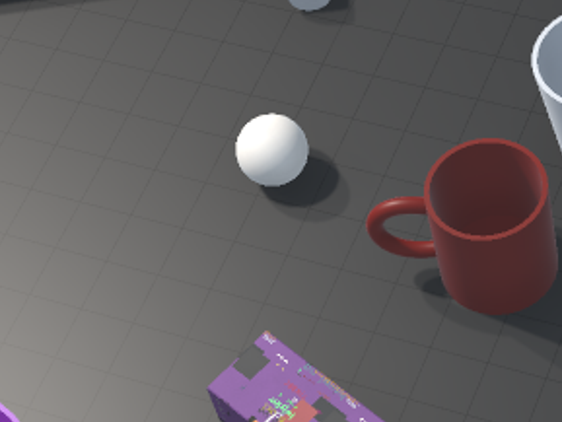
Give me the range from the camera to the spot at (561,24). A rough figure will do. 124 cm
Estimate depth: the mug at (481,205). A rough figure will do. 126 cm
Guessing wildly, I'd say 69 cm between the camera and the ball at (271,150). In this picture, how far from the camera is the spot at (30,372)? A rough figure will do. 127 cm
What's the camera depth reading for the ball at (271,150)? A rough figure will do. 128 cm
